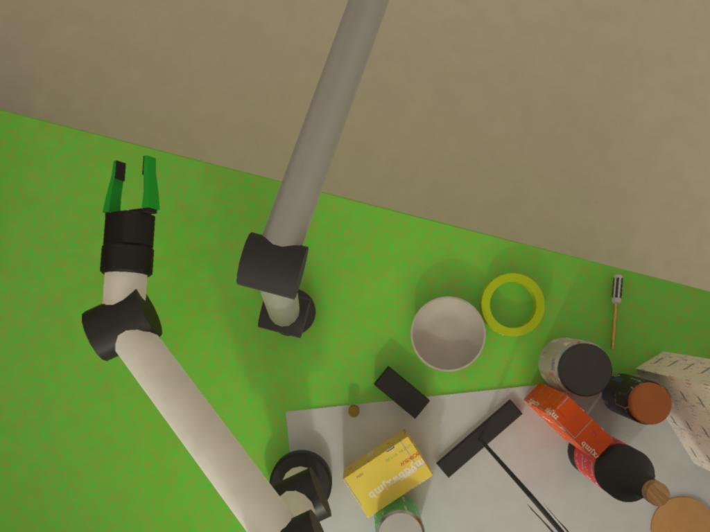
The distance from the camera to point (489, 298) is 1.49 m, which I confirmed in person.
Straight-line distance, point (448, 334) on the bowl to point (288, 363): 0.3 m.
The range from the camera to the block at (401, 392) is 1.48 m.
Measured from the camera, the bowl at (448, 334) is 1.51 m away.
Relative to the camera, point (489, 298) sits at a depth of 1.49 m.
